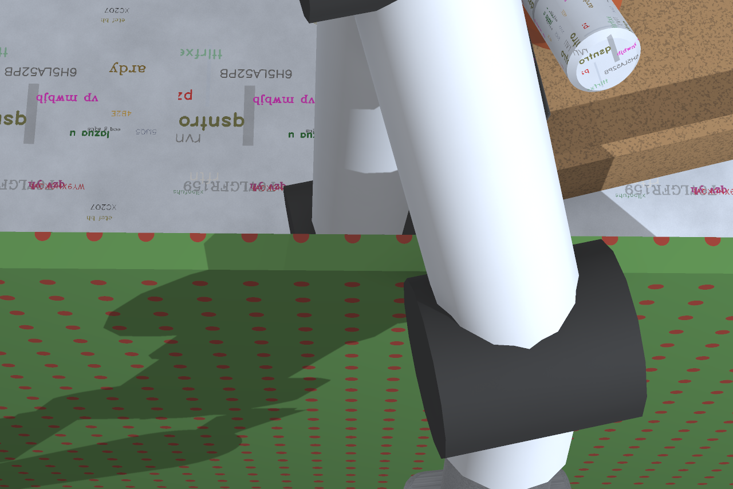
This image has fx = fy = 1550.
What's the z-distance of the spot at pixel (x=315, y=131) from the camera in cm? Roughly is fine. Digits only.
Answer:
92
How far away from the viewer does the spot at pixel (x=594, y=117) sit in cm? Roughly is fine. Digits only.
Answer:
140
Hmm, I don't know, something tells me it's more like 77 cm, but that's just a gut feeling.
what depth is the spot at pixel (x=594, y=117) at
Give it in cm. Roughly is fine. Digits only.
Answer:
140
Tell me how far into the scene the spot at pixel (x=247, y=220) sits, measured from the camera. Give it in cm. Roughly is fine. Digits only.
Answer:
136
